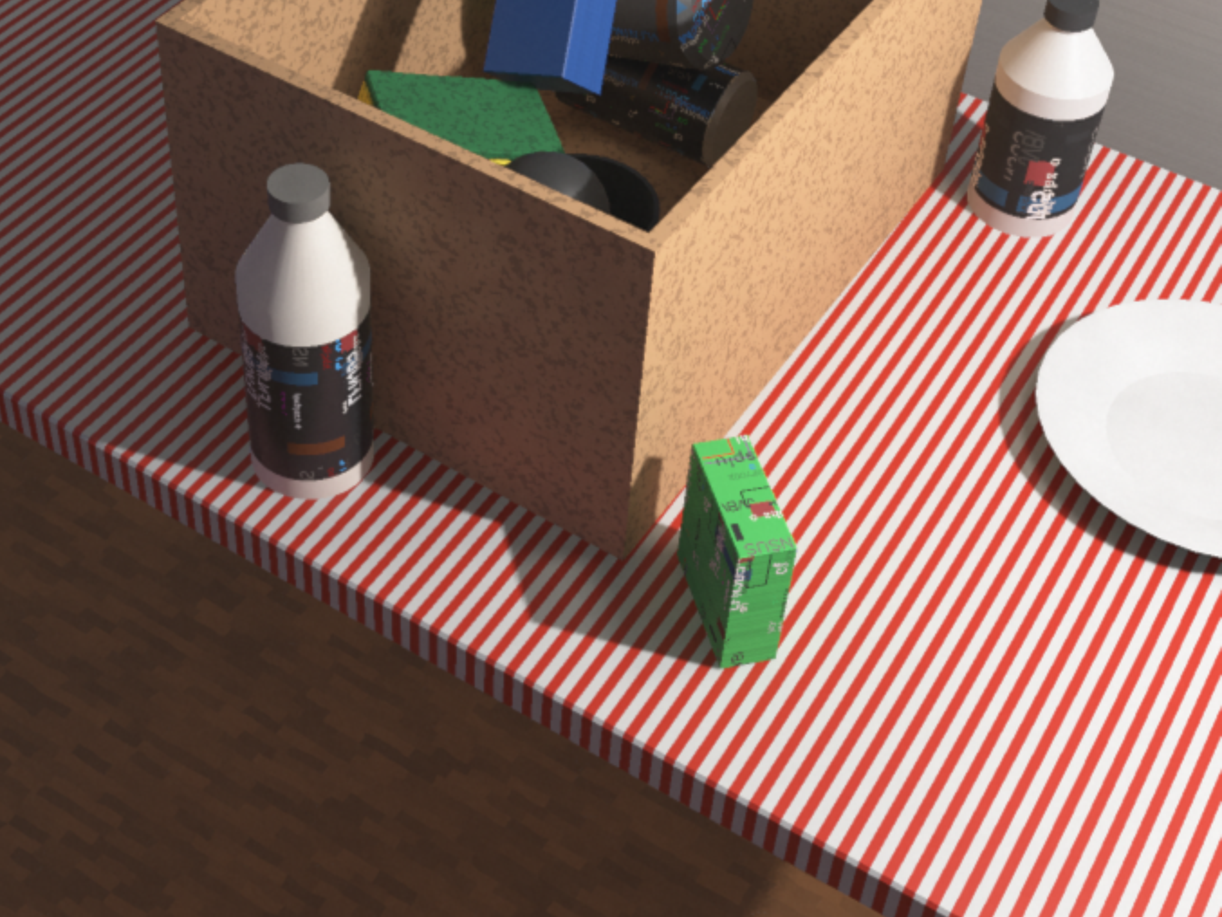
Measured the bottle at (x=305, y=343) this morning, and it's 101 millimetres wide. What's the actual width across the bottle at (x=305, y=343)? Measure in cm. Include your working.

Physical span = 10.1 cm, as given
So the width is 10.1 cm.
